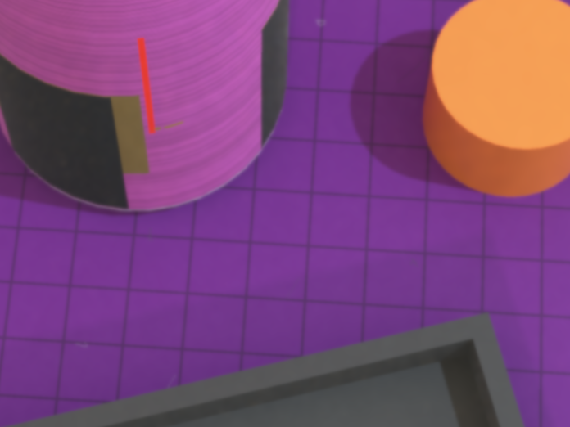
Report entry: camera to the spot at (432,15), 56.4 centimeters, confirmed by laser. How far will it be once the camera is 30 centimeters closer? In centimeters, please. 26.4 centimeters
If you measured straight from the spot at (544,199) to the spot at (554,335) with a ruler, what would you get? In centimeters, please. ~4.2 centimeters
